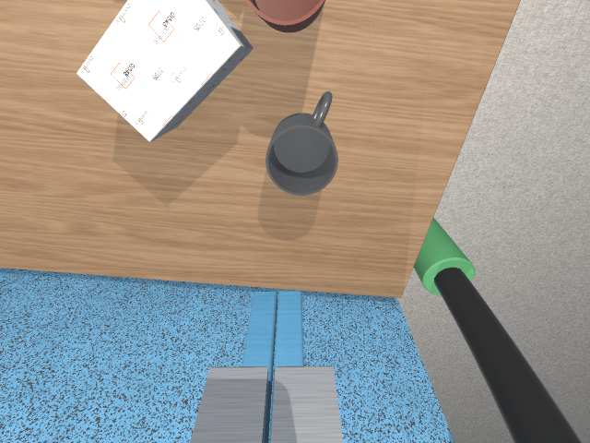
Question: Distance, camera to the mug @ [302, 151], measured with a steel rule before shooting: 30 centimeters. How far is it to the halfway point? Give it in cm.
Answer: 15cm

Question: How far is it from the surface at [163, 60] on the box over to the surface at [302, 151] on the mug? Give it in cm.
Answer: 15cm

